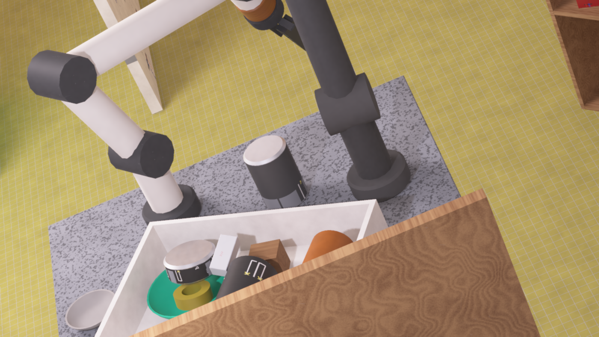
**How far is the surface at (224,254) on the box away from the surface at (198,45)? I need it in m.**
2.6 metres

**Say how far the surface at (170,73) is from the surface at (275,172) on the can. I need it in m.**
2.41 metres

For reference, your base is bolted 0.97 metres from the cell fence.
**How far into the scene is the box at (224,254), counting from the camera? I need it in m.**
2.57 metres

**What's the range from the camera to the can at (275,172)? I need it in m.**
2.68 metres

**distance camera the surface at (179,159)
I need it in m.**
4.67 metres

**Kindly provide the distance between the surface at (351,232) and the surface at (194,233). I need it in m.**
0.27 metres

